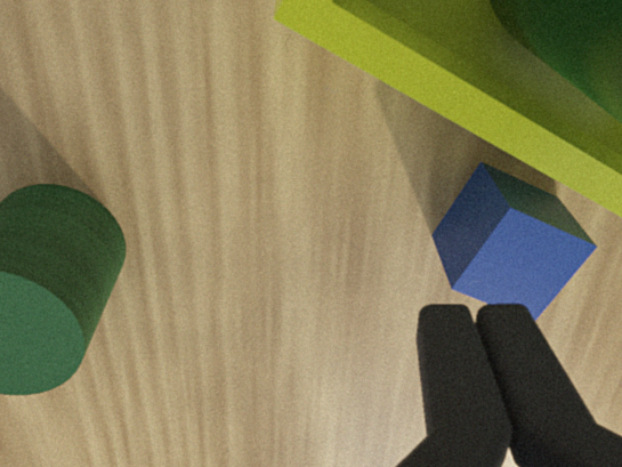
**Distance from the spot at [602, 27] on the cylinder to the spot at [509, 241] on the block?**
~0.072 meters

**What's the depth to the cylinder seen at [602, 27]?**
~0.085 meters

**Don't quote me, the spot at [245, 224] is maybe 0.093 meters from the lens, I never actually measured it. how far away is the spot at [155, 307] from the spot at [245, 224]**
~0.042 meters

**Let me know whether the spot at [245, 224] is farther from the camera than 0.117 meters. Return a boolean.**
True

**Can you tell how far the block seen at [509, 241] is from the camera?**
~0.15 meters

